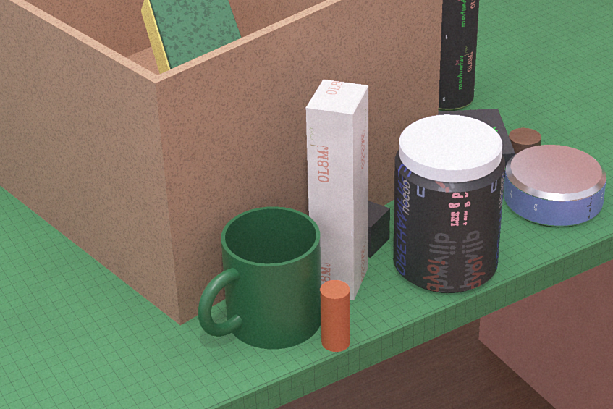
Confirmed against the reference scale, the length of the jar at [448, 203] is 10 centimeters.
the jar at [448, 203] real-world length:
10 centimeters
